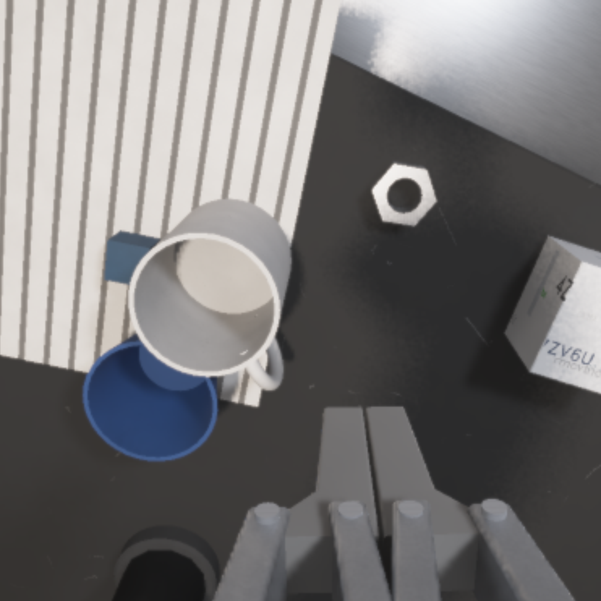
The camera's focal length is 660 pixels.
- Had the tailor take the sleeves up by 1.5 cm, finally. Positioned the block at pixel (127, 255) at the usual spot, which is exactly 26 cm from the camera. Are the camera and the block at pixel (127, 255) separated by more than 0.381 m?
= No
